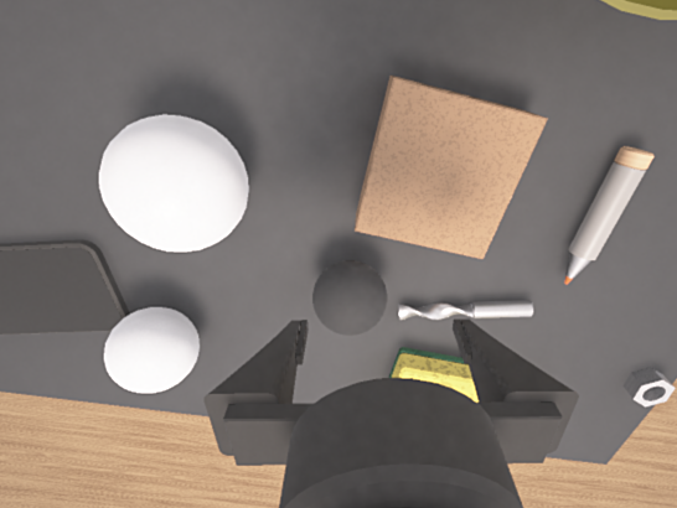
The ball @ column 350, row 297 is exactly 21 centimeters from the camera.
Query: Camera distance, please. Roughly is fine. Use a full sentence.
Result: The ball @ column 350, row 297 is at a depth of 21 centimeters.
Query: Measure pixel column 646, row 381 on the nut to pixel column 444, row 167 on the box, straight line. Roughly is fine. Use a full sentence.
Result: A straight line from pixel column 646, row 381 on the nut to pixel column 444, row 167 on the box would be 24 centimeters long.
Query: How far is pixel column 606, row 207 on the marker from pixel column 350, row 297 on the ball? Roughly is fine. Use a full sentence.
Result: As the crow flies, pixel column 606, row 207 on the marker to pixel column 350, row 297 on the ball is 16 centimeters.
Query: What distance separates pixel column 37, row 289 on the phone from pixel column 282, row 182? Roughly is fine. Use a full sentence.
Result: Going straight from pixel column 37, row 289 on the phone to pixel column 282, row 182 covers 19 centimeters.
